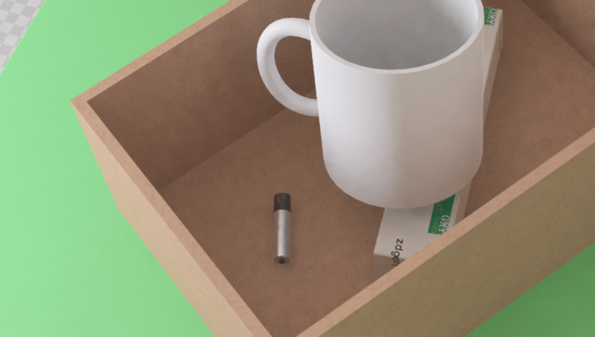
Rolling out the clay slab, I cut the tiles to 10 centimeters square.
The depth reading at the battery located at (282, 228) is 81.4 centimeters.
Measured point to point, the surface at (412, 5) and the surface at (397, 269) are 17 centimeters apart.
